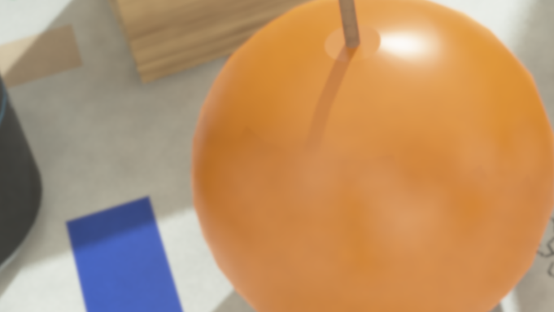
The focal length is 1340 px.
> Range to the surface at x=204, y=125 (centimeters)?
approx. 22.5cm
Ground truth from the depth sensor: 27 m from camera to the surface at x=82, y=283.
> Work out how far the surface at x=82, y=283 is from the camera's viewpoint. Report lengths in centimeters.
About 26.7cm, going by the photo. Is 27 m a typo?
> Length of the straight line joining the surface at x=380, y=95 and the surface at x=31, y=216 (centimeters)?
approx. 9.5cm
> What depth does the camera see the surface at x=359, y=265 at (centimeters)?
approx. 20.7cm
